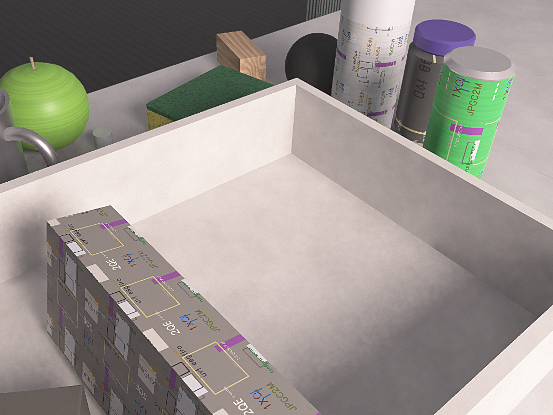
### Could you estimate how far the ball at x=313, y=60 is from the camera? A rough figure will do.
around 61 cm

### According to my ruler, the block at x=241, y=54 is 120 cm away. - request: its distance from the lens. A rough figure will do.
120 cm

